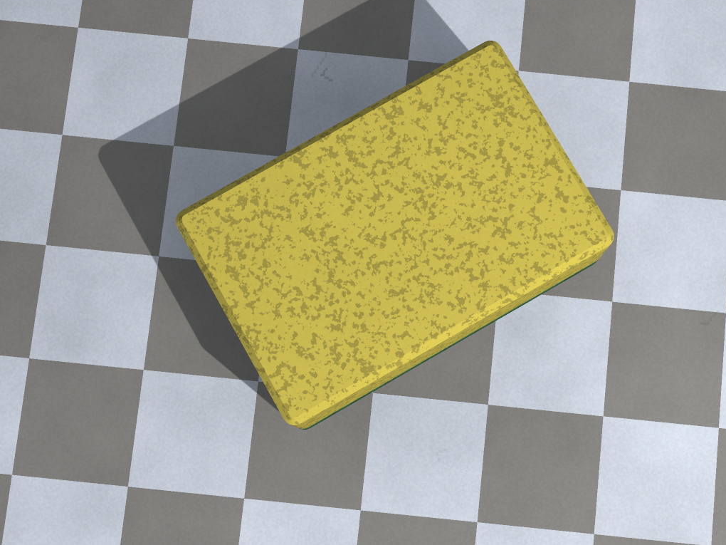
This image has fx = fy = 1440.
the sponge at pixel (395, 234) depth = 39.7 cm
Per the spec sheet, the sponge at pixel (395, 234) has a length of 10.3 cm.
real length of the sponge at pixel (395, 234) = 10.3 cm
